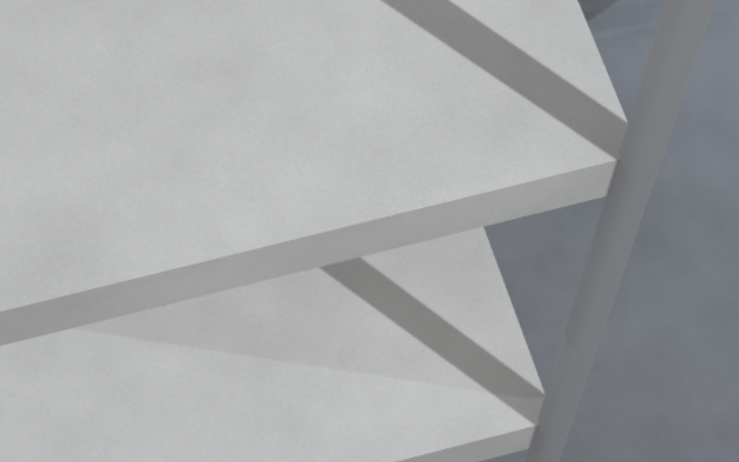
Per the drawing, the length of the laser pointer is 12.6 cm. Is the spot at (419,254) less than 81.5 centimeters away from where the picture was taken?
Yep
